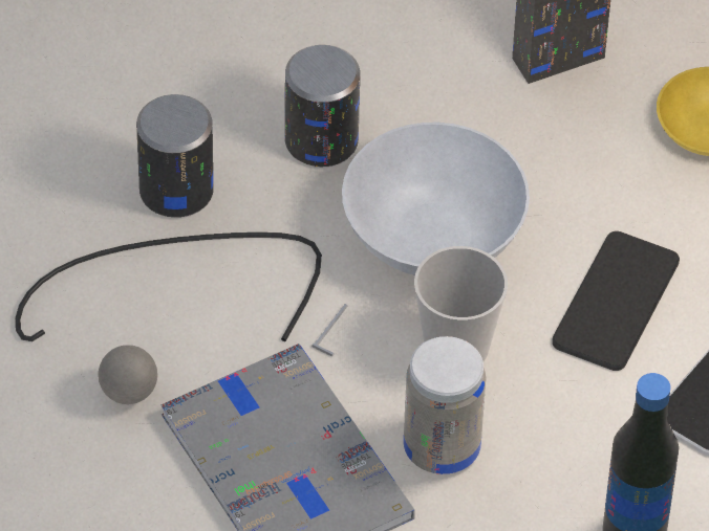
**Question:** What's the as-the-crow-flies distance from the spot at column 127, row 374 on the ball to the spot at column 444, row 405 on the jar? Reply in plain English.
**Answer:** Roughly 0.31 metres in a straight line.

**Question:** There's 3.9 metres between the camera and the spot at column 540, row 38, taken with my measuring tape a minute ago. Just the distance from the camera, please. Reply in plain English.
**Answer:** It's 3.9 metres, as stated.

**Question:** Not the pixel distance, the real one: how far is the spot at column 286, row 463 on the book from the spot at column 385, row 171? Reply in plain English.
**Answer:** 0.35 metres

